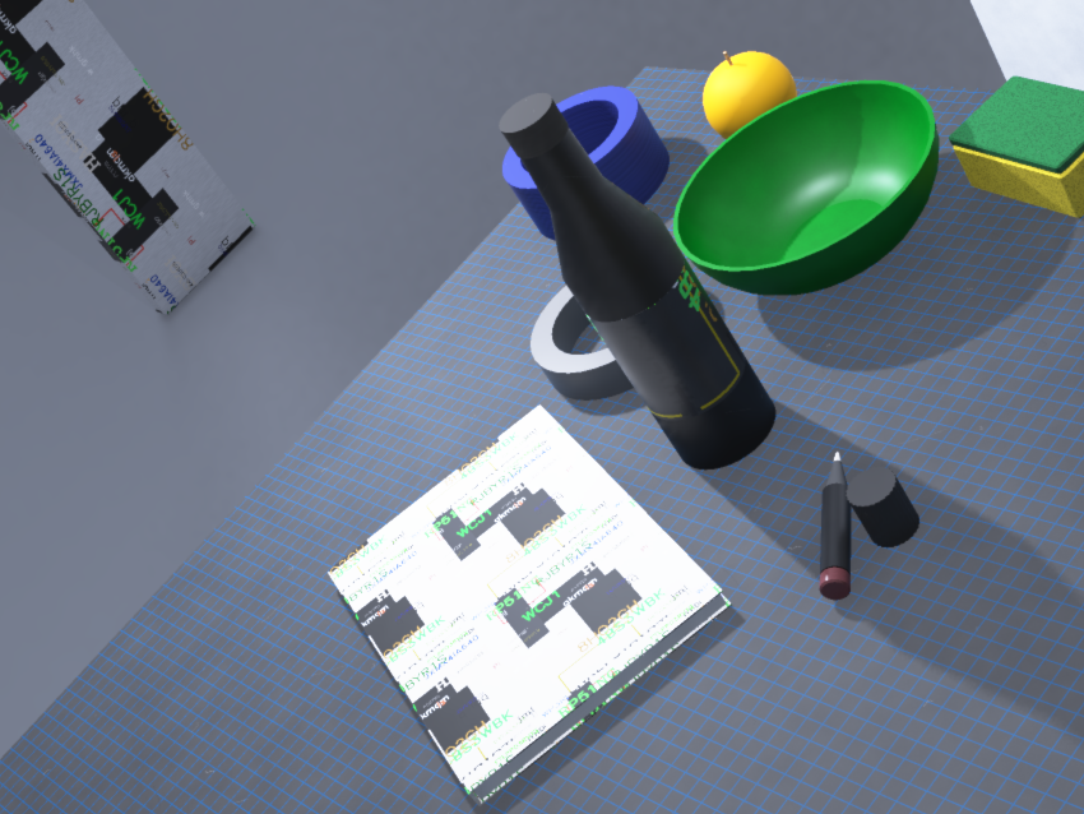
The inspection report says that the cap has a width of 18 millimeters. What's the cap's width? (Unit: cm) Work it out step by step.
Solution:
Real span = 1.8 cm, as given
Answer: 1.8 cm
